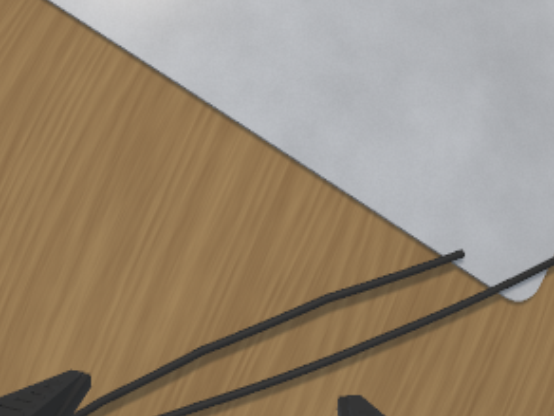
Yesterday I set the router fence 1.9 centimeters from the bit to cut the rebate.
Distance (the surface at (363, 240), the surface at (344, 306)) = 2.3 centimeters
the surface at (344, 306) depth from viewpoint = 16.8 centimeters
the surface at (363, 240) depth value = 17.1 centimeters
